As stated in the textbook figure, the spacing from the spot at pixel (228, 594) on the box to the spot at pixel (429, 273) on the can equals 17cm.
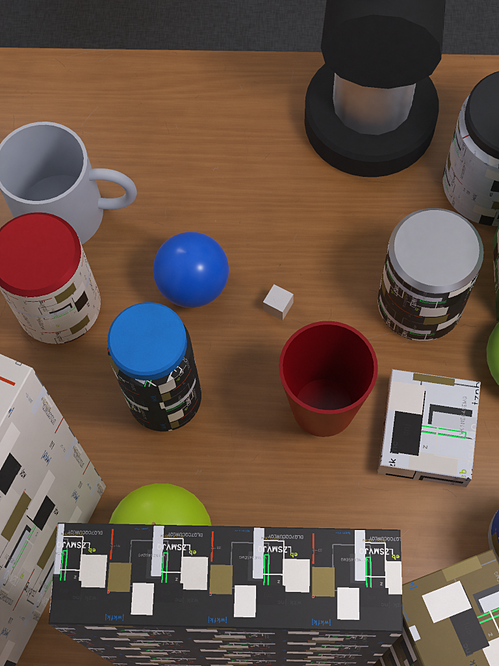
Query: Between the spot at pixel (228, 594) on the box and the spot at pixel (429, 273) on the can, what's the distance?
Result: It comes to 17cm.
